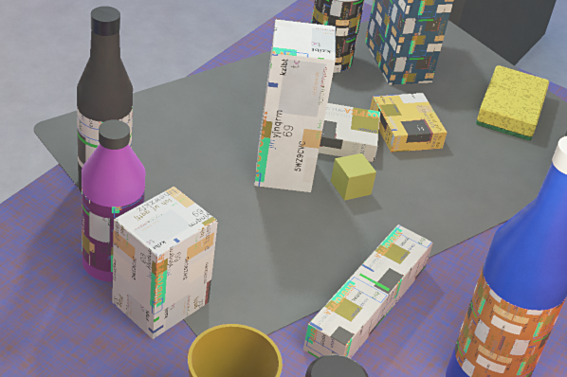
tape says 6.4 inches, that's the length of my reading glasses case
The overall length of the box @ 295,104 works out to 7.8 inches.
